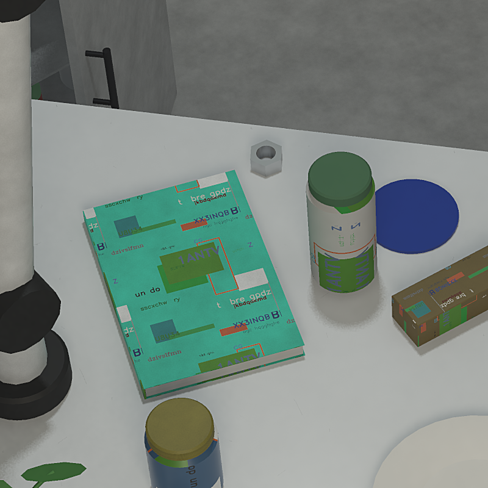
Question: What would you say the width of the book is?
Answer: Approximately 0.17 metres.

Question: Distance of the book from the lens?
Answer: The depth is 2.41 metres.

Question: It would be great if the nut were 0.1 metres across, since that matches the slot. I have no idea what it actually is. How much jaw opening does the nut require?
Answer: My estimate is 0.03 metres.

